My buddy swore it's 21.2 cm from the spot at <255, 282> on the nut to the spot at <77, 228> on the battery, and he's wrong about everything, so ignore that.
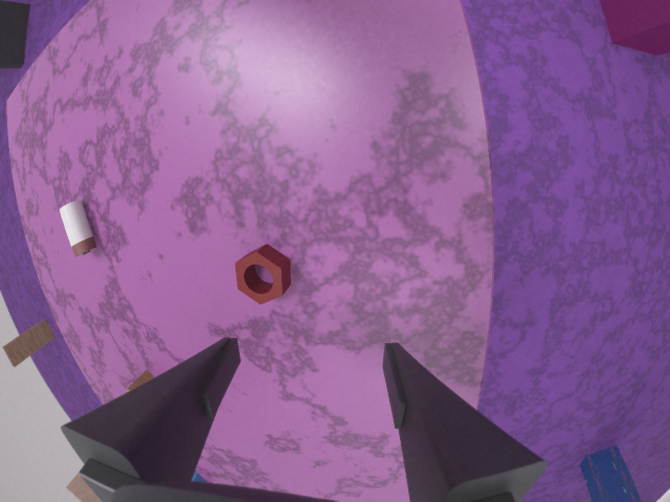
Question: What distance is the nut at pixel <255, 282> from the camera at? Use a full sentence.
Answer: The nut at pixel <255, 282> has a depth from the camera of 19.6 cm.

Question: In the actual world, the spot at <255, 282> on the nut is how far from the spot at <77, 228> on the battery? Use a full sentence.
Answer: Measured point to point, the spot at <255, 282> on the nut and the spot at <77, 228> on the battery are 19.3 cm apart.

